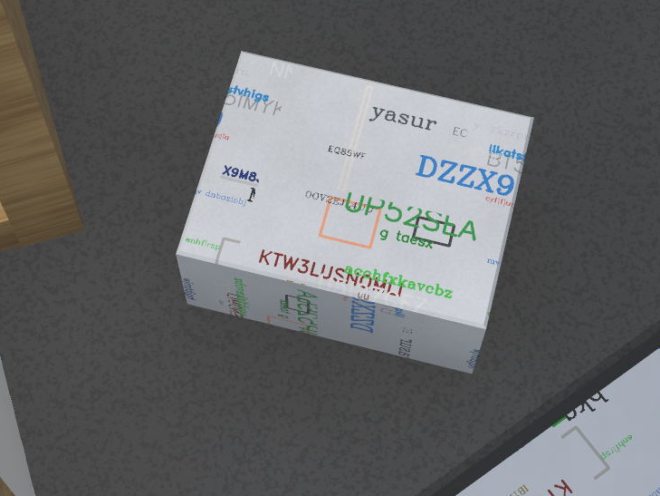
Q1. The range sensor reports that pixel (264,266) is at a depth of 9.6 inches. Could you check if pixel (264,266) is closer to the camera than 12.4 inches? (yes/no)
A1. yes

